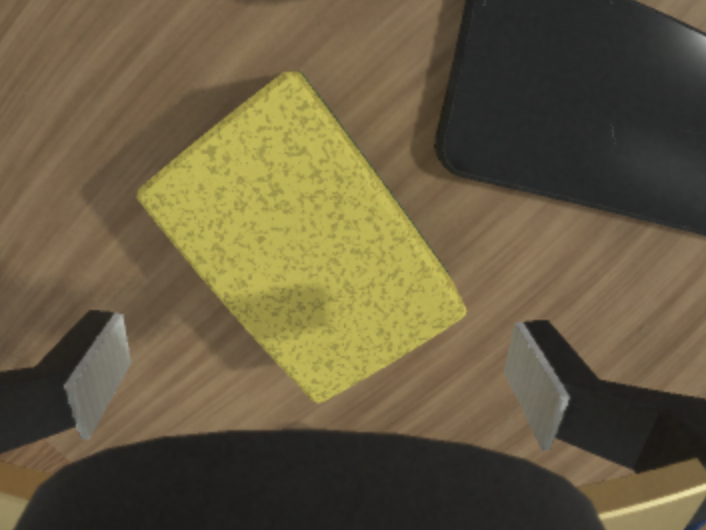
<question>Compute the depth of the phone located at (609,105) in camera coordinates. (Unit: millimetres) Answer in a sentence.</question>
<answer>The depth is 146 mm.</answer>
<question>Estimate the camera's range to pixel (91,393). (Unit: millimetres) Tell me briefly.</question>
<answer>Roughly 81 mm.</answer>
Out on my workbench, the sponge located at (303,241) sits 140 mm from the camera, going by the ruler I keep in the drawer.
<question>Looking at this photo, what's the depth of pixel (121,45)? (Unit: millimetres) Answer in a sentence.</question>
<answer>That's 145 mm.</answer>
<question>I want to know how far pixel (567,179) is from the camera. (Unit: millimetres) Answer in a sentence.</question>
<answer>It's 159 mm away.</answer>
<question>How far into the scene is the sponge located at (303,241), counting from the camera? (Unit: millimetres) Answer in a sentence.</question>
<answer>No need to estimate: it's 140 mm.</answer>
